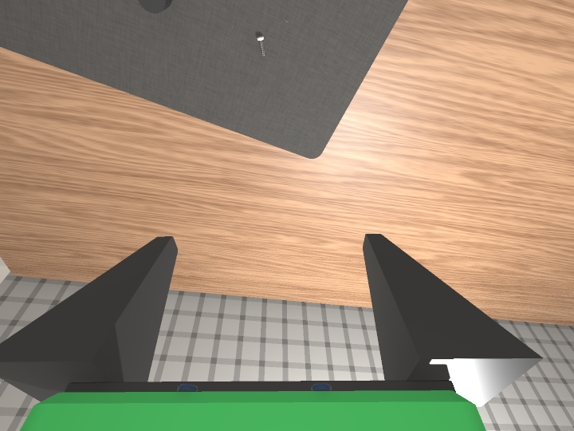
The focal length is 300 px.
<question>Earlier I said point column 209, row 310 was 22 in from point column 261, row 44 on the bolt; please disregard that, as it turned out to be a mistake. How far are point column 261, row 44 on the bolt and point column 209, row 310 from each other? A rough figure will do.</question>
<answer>21 in.</answer>
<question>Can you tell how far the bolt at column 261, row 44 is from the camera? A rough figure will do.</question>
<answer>13 in.</answer>
